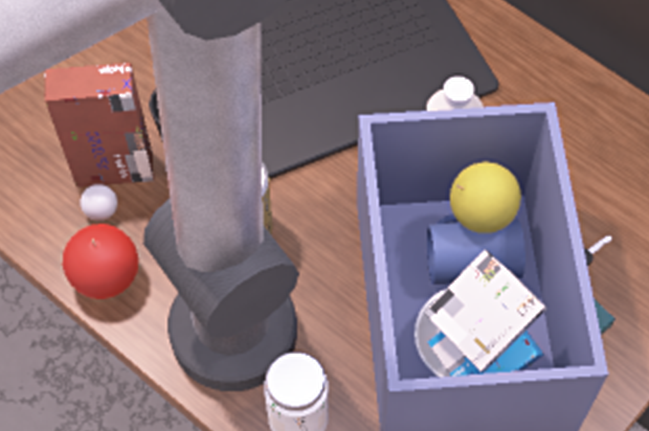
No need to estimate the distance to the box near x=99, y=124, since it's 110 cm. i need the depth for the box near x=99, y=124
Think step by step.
Depth = 110.0 cm (your figure)
So the depth is 110.0 cm.
